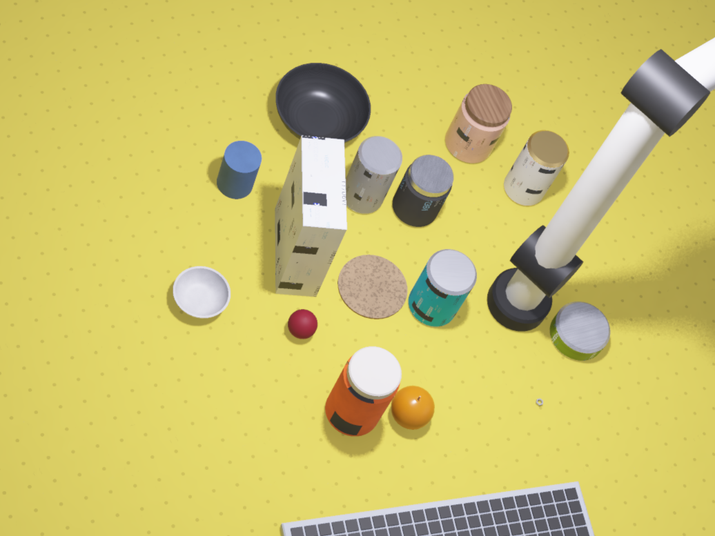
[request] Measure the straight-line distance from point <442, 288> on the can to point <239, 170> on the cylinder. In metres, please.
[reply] 0.34
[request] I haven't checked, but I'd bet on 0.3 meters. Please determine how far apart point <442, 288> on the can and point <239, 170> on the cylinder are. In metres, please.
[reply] 0.34
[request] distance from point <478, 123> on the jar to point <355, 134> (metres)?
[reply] 0.19
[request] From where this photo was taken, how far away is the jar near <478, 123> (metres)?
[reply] 2.31
